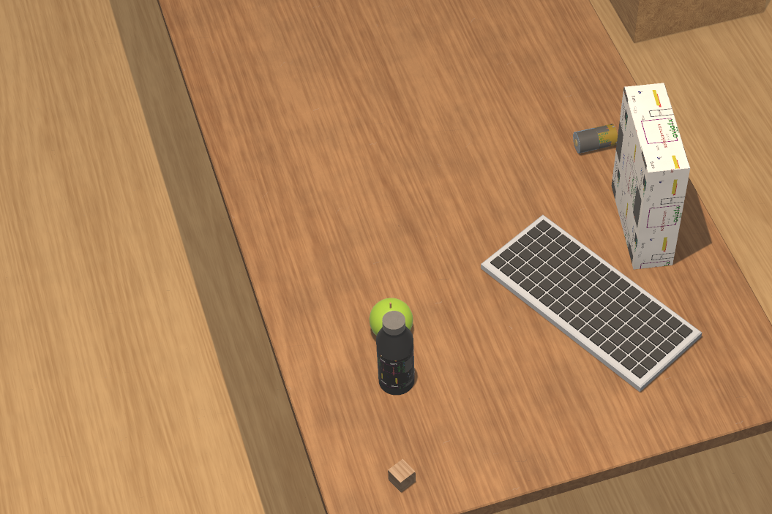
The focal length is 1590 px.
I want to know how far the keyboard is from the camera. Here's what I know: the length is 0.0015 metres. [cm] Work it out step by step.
0.0015 metres can't be right, so I'll go by the picture.
Physical size ≈ 29.9 cm
Edges: (512, 239), (672, 363)
Apparent size = sqrt((672 - 512)^2 + (363 - 239)^2) = 202 px
Distance from the camera = focal length * physical size / apparent size = 1590 * 29.9 / 202 = 235.4 cm
